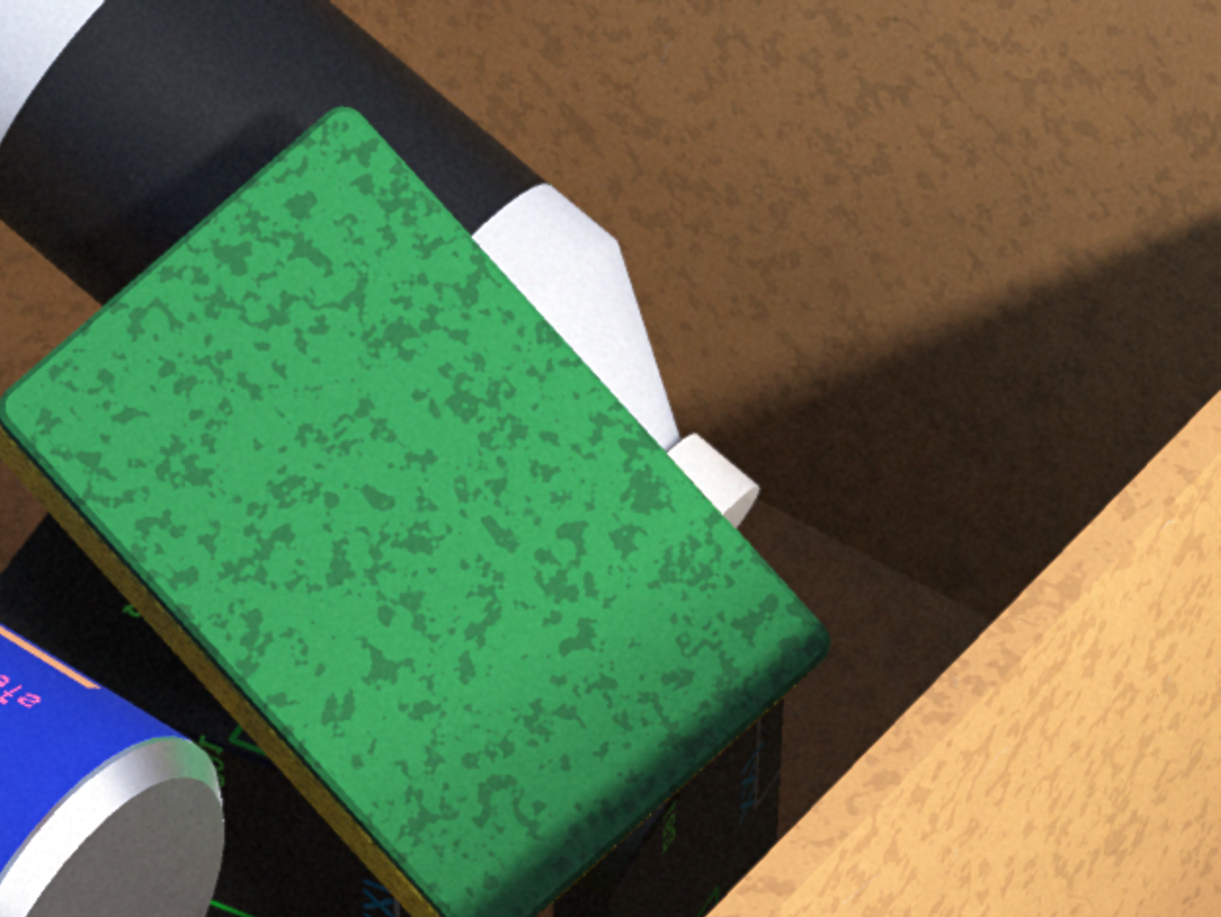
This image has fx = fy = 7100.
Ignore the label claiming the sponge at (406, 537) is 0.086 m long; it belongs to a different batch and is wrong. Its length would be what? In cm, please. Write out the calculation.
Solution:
Distance ≈ 107.3 cm
Opposite edges: (158, 259), (653, 811)
Span in the image = √((653 - 158)² + (811 - 259)²) = 741 px
Actual span = distance · span in the image / focal length = 107.3 · 741 / 7100 = 11.2 cm
